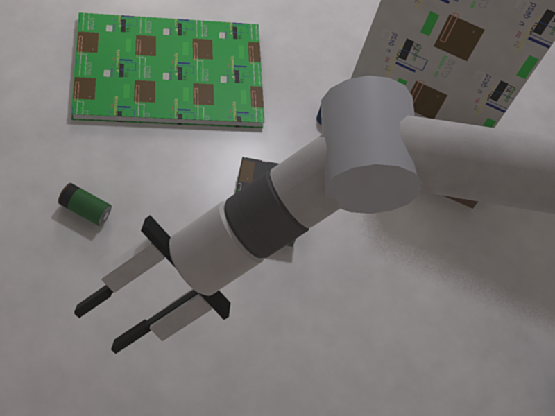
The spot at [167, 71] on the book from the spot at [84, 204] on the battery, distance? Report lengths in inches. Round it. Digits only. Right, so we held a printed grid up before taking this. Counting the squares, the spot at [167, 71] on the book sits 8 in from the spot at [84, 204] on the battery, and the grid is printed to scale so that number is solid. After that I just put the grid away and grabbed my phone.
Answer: 8
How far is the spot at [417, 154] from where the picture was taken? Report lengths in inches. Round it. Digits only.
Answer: 21
